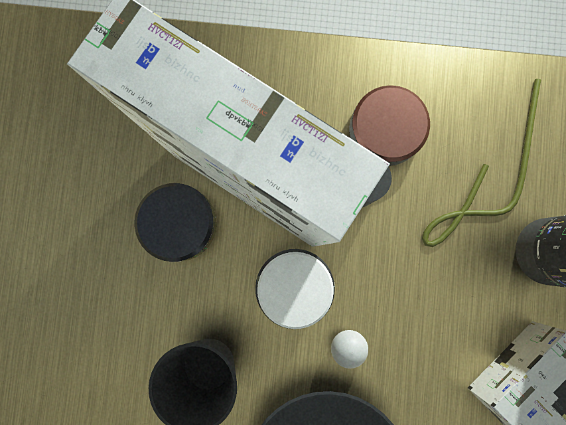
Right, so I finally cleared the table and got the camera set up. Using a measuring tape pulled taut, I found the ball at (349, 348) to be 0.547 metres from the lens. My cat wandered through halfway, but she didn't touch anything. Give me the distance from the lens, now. 0.547 metres.
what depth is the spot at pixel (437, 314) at 0.591 metres.
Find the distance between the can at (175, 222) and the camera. 0.564 metres.
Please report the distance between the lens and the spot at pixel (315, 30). 1.404 metres.
